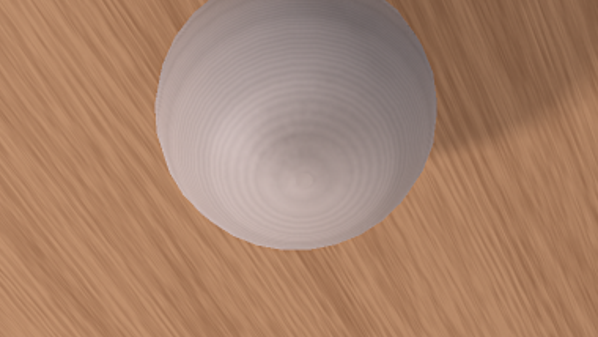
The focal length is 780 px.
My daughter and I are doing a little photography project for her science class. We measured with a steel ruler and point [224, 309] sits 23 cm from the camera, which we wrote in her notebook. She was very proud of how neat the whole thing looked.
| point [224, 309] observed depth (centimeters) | 23 |
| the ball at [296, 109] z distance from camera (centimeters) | 14 |
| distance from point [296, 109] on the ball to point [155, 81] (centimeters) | 7 |
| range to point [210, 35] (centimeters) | 15 |
